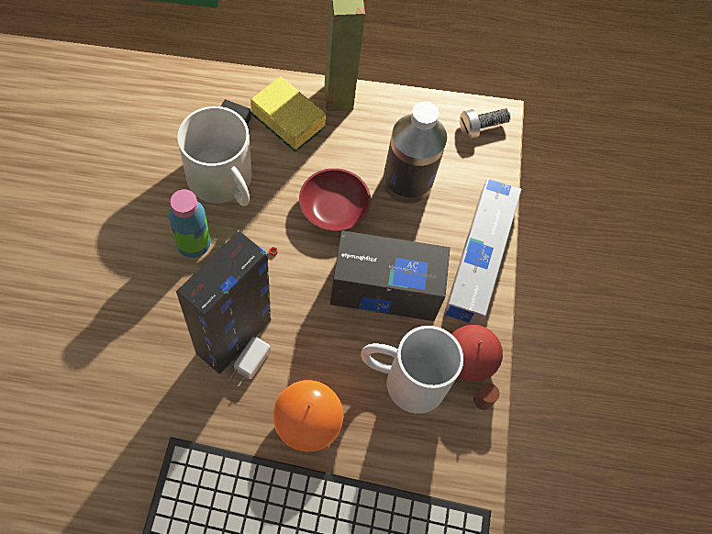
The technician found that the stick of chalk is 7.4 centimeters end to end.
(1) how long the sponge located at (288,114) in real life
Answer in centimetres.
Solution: It's 9 centimeters long.
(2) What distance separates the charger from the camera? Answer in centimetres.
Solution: Roughly 91 centimeters.
